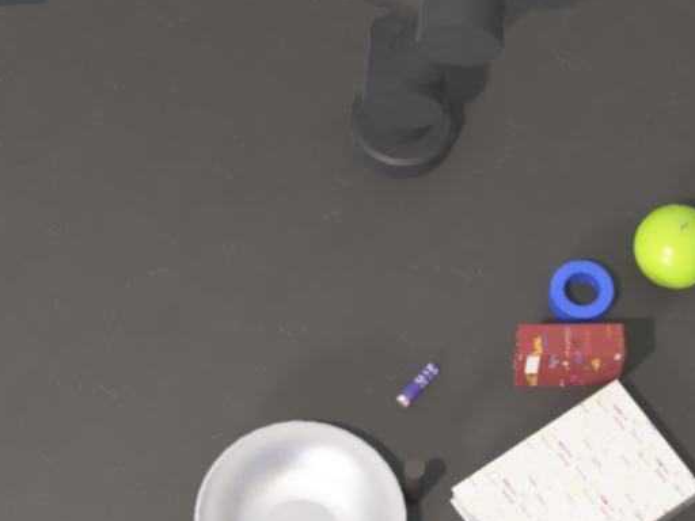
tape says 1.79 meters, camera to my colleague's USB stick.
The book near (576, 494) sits 2.59 meters from the camera.
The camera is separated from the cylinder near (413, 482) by 2.56 meters.
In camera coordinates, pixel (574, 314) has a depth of 2.67 meters.
